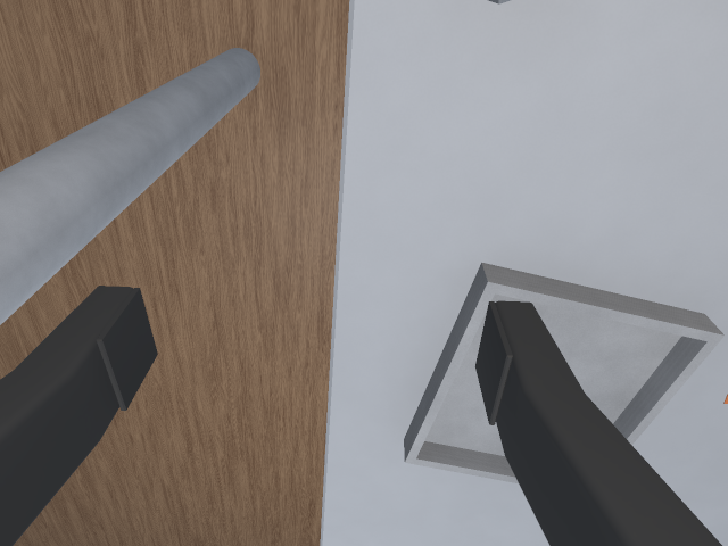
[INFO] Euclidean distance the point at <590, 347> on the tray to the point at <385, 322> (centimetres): 11
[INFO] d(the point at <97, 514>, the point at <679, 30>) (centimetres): 245
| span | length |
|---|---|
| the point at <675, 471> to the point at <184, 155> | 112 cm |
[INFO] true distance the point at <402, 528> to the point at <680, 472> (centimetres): 20
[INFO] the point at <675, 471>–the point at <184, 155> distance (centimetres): 112
